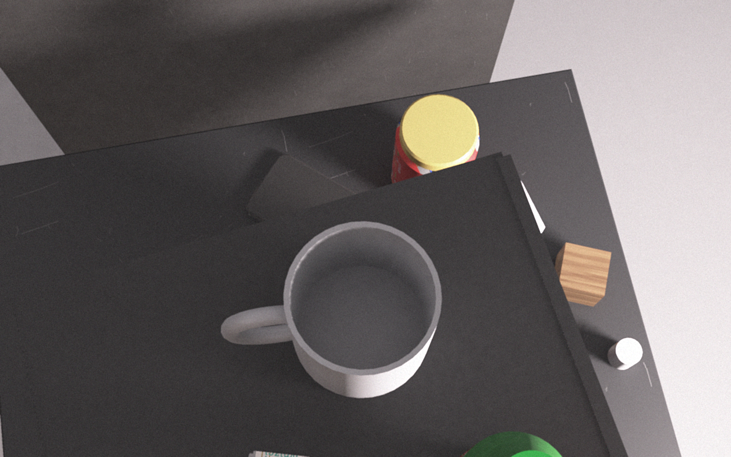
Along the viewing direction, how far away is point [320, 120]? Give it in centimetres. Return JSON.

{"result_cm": 97.1}

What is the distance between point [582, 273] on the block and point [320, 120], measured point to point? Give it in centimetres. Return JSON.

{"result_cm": 29.9}

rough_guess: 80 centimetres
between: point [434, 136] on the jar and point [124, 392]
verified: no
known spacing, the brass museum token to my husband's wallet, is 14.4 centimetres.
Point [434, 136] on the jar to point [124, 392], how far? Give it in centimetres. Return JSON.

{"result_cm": 38.3}

